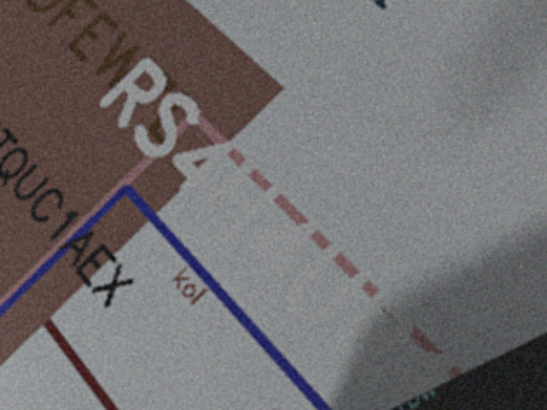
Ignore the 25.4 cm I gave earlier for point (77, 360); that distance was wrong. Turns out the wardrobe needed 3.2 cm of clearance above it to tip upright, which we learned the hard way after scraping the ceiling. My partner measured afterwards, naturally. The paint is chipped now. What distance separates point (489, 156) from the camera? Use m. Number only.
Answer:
0.248
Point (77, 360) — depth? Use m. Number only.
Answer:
0.27
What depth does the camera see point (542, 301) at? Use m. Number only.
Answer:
0.226
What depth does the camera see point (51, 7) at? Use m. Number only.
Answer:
0.335
